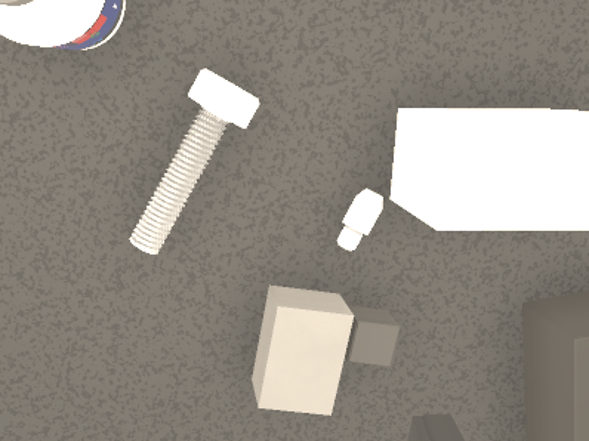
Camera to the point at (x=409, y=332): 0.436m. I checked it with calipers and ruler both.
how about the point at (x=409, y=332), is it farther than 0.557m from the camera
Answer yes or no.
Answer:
No.
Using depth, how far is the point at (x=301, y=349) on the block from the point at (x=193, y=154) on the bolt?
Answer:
~0.135m.
